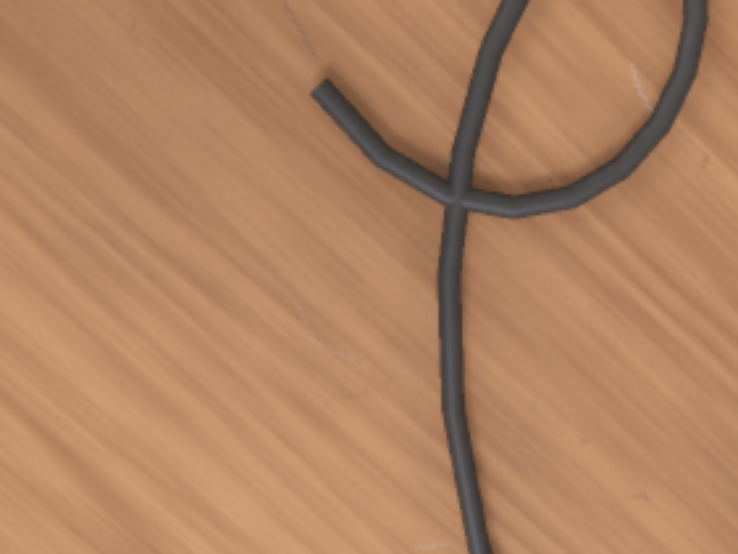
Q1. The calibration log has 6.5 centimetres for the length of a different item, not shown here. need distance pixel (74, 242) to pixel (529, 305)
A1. Taking depth into account, pixel (74, 242) and pixel (529, 305) are 8.4 centimetres apart.

